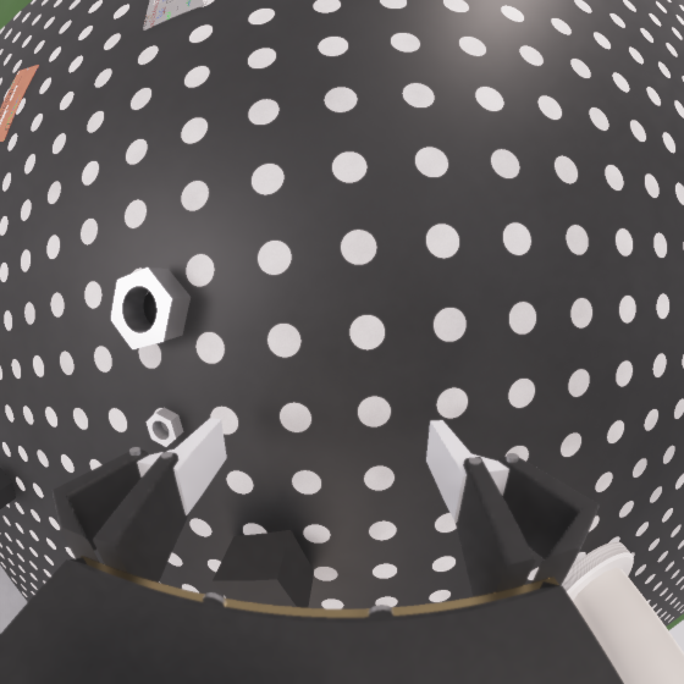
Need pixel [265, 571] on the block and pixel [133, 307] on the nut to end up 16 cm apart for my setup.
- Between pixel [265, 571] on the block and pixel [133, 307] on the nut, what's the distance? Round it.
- Approximately 17 cm.
